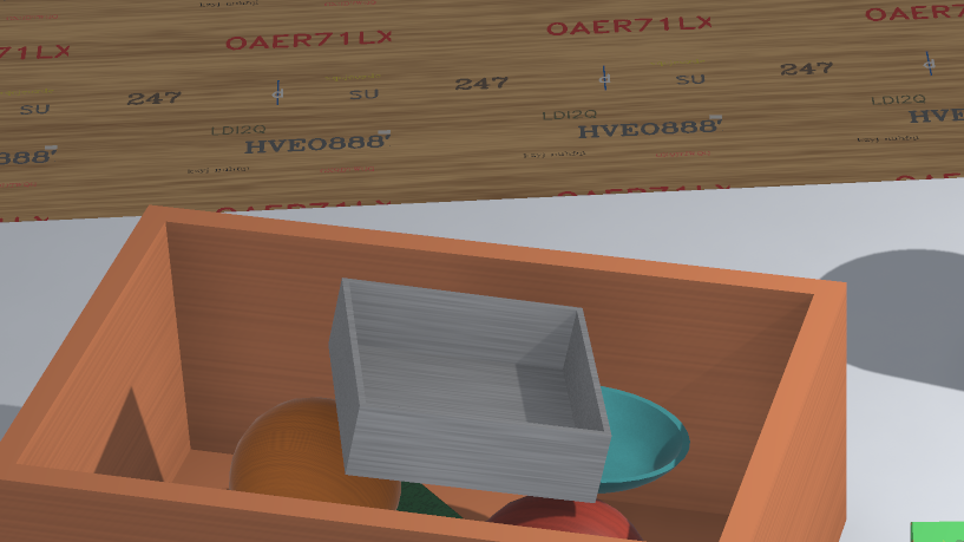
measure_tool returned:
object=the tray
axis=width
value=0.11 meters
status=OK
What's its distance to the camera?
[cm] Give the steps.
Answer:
Physical size ≈ 11.0 cm (given)
Endpoints: (333, 374), (605, 406)
Apparent size = √((605 - 333)² + (406 - 374)²) = 274 px
Focal length ≈ 4320 px
Distance = focal length · physical size / apparent size = 4320 · 11.0 / 274 = 173.4 cm
